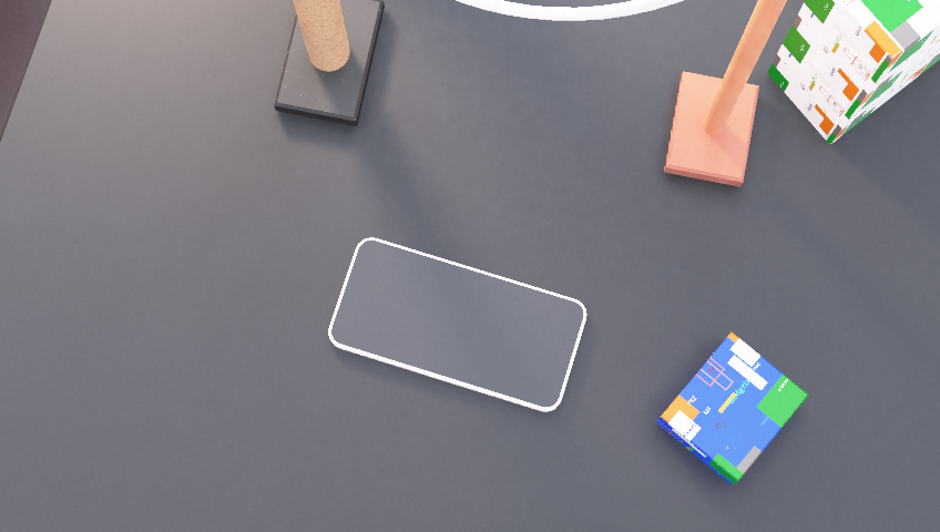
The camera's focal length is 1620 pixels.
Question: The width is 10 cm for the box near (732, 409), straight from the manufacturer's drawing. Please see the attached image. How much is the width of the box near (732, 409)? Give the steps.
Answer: Actual size ≈ 10.0 cm (given)
There's nothing to calculate: the width is 10.0 cm.
